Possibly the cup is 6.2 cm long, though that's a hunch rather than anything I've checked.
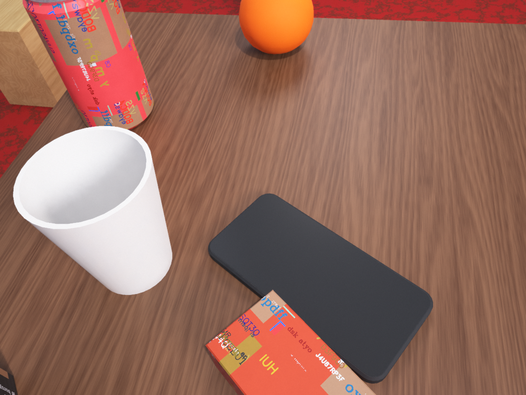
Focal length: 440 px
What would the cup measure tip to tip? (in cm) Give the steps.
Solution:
Distance ≈ 27.7 cm
Edges: (44, 145), (172, 253)
Span in the image = √((172 - 44)² + (253 - 145)²) = 167 px
Actual span = distance · span in the image / focal length = 27.7 · 167 / 440 = 10.5 cm
